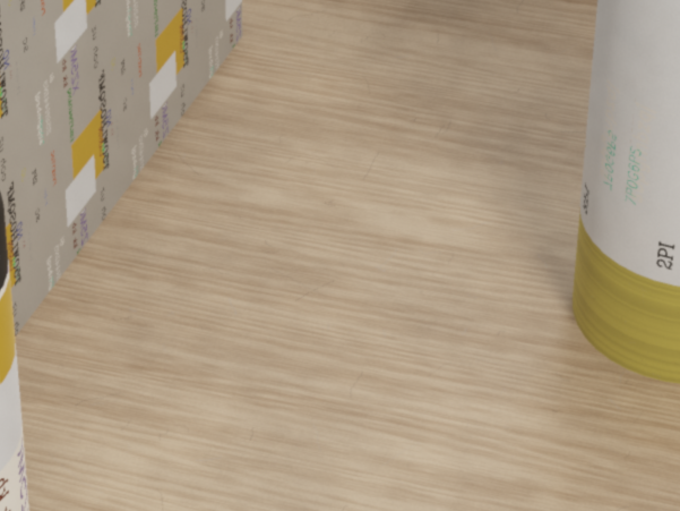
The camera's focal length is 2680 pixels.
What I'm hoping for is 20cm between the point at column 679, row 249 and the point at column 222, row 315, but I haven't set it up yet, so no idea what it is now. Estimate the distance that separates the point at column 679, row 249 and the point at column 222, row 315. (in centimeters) 15.7cm
